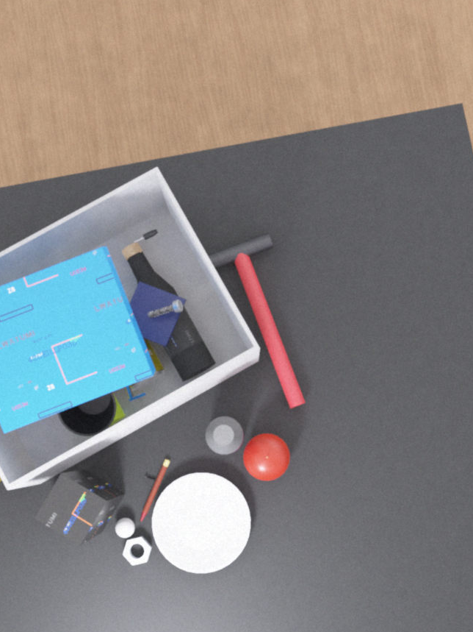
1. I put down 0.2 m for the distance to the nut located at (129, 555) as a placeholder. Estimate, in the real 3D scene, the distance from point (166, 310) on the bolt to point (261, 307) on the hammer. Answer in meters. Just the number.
0.16
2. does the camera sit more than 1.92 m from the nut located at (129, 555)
No.
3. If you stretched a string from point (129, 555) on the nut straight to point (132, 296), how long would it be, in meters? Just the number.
0.4
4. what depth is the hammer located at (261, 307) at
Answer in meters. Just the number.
1.61
